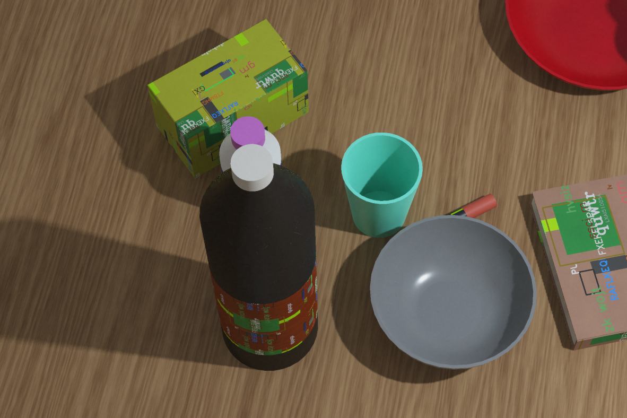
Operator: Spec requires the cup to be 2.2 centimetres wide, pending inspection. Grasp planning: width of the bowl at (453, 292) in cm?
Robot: 14.6 cm
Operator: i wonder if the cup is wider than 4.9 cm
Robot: Yep
